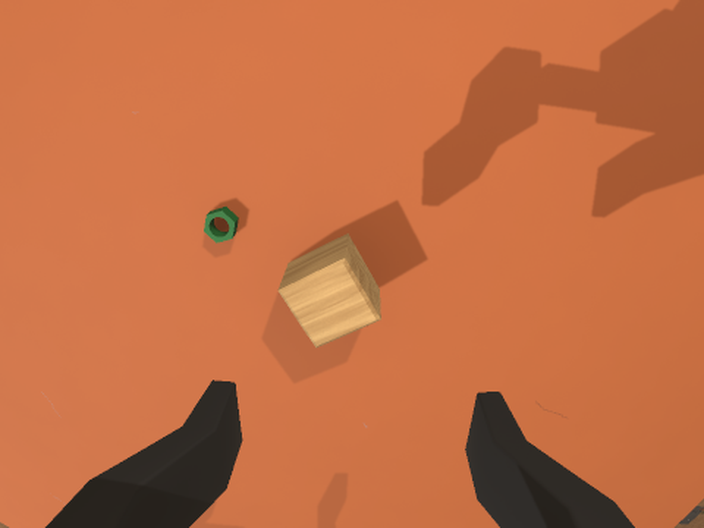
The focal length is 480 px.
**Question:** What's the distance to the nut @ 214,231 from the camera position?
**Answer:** Roughly 7.8 inches.

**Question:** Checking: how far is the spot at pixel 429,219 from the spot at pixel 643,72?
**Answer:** Looks like 4.5 inches.

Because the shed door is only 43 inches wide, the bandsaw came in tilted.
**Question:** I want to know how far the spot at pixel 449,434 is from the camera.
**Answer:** 9.6 inches from the camera.

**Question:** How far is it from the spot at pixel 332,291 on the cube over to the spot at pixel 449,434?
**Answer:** ~4.8 inches

